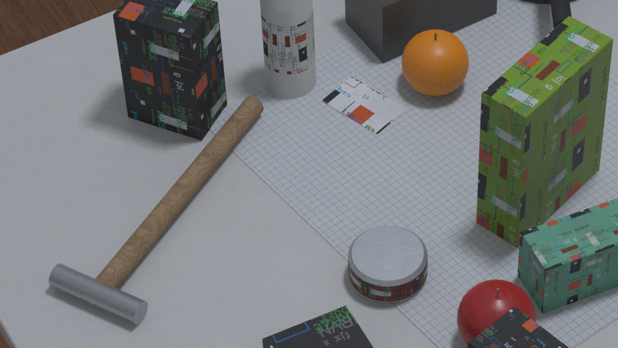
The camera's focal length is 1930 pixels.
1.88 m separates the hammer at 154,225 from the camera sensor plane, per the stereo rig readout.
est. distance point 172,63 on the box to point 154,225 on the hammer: 0.17 m
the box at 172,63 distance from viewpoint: 1.92 m
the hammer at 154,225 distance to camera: 1.88 m
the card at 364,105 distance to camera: 2.01 m
